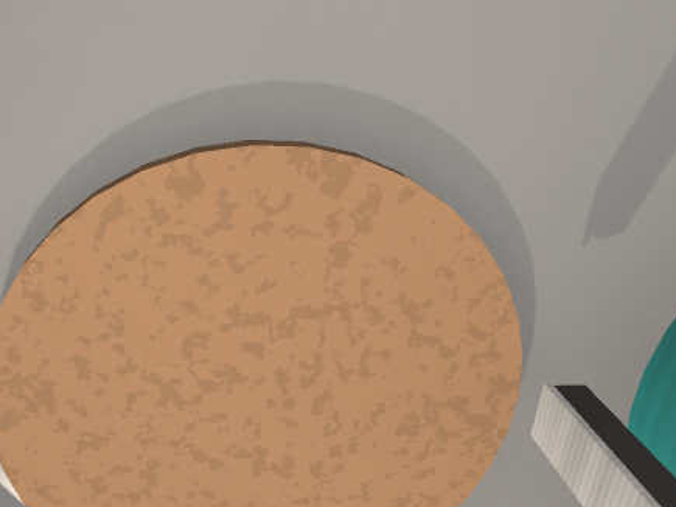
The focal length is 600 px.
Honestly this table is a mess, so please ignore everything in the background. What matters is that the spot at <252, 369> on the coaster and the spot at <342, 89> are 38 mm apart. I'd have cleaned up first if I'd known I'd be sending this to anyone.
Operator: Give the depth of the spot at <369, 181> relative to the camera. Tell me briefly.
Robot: Depth: 75 mm.
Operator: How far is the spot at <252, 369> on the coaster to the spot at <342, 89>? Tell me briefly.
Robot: It's 38 mm, as stated.
